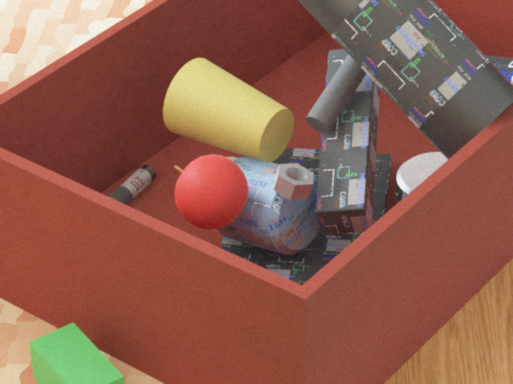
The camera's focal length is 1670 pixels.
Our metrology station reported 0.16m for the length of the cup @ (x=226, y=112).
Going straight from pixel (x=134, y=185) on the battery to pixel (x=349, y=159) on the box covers 0.32m.
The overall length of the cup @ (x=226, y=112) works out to 0.16m.
